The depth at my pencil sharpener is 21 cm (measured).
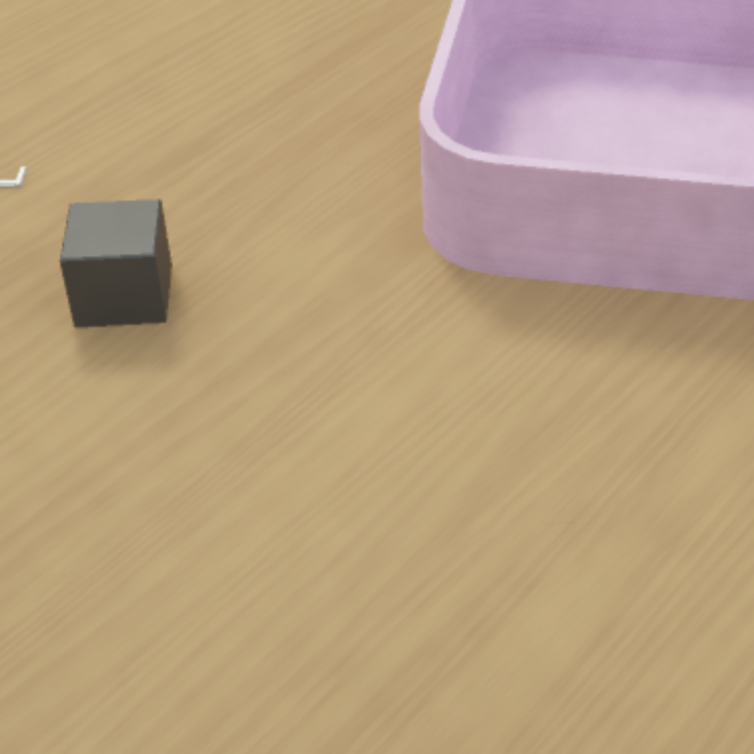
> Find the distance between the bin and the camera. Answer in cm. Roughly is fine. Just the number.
101
